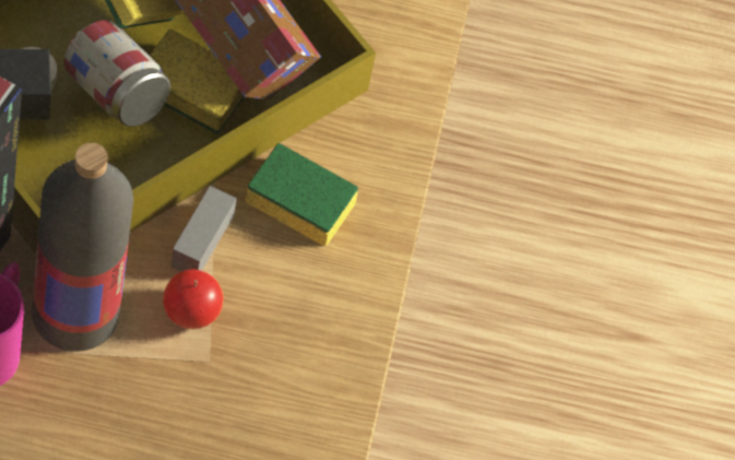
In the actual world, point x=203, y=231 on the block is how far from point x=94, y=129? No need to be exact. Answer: 0.2 metres
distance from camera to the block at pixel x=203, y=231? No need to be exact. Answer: 4.3 metres
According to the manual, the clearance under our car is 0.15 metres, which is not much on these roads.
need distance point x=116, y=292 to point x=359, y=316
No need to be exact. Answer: 0.3 metres
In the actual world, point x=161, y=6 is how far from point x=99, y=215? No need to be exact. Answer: 0.4 metres
